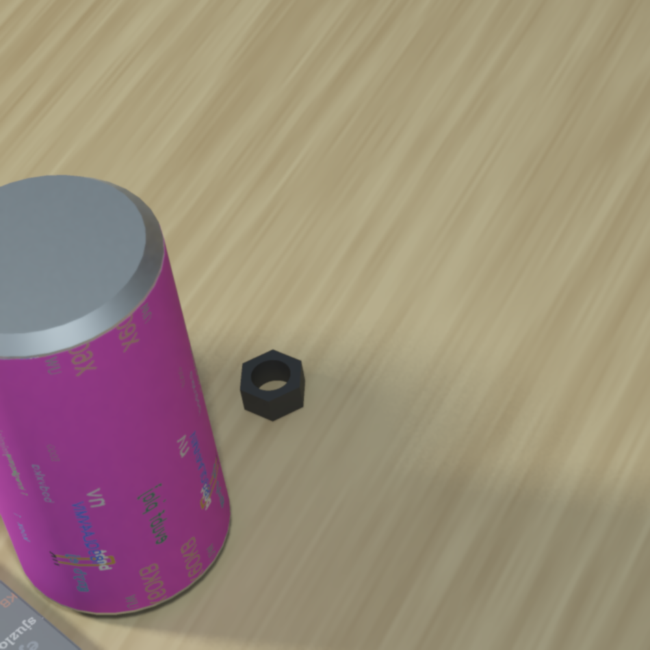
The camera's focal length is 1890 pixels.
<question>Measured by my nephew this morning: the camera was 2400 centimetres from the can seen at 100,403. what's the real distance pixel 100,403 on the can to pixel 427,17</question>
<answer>29.7 centimetres.</answer>
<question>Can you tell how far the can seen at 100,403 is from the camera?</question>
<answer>It looks closer to 48.9 centimetres, so I'd double-check that 2400 centimetres.</answer>
